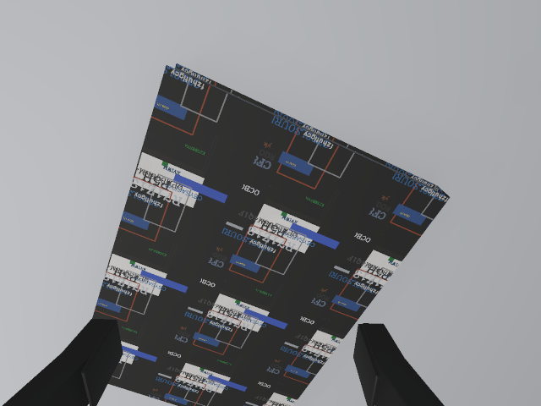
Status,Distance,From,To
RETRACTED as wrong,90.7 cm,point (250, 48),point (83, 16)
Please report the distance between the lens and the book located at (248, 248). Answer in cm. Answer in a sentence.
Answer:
Relative to the camera, the book located at (248, 248) sits at a depth of 20.2 cm.
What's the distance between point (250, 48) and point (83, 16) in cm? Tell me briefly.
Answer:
Straight-line distance, point (250, 48) to point (83, 16): 8.5 cm.
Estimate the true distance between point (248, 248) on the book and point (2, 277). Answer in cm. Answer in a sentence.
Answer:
The straight-line distance between point (248, 248) on the book and point (2, 277) is 18.5 cm.
